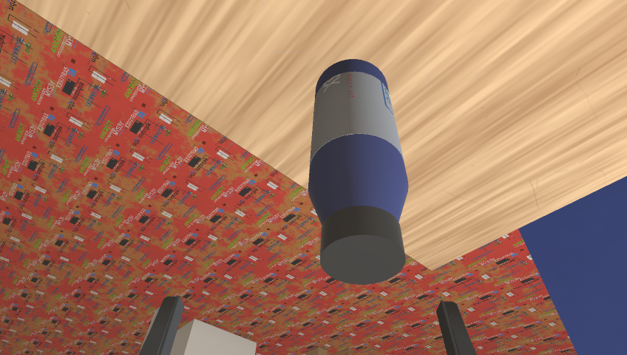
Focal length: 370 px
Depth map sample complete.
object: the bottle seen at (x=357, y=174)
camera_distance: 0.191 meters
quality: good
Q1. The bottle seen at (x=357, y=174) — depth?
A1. It's 0.191 meters, as stated.

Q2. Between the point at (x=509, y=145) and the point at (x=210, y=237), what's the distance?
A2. Straight line: 2.267 meters.

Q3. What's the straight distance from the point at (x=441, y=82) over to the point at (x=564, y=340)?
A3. 3.806 meters

